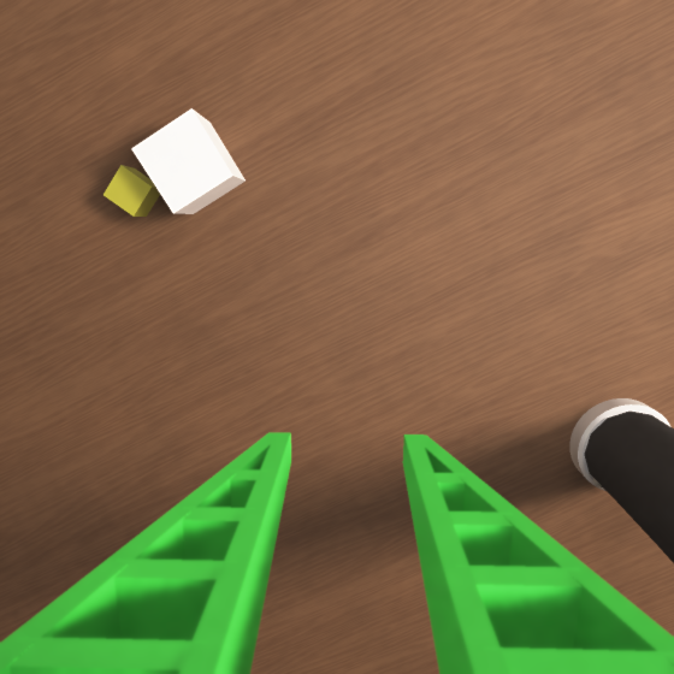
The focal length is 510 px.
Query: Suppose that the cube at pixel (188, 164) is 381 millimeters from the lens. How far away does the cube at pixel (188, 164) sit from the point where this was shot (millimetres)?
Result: It's 381 millimeters away.
